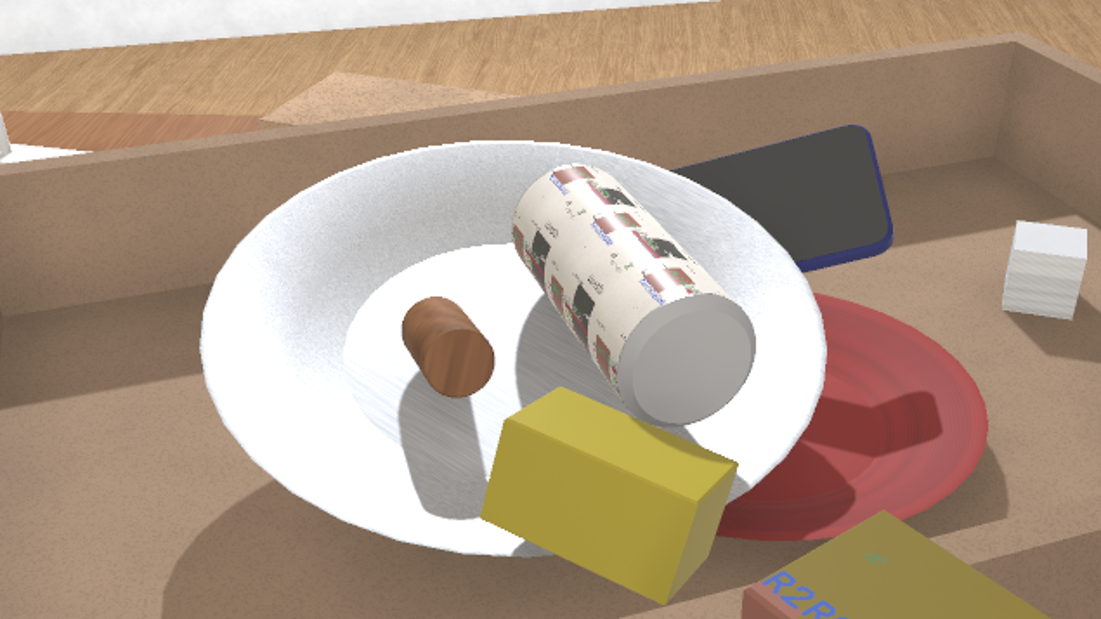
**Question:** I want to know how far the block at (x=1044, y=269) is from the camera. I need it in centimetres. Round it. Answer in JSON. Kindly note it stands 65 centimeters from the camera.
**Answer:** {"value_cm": 65}

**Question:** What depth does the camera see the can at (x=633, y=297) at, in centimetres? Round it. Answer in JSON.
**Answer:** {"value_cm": 47}

